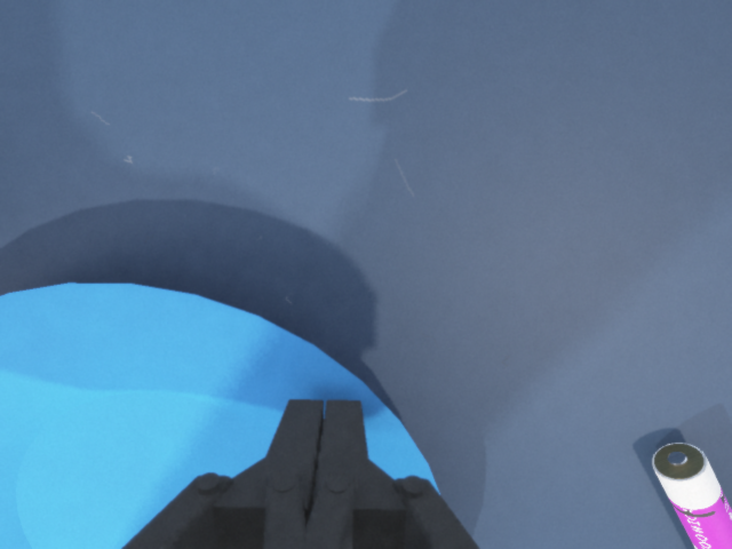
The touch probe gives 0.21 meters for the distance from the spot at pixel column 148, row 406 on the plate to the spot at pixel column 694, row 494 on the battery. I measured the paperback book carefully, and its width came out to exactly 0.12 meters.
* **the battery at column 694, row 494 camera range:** 0.17 meters
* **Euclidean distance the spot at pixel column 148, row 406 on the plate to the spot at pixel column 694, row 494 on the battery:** 0.21 meters
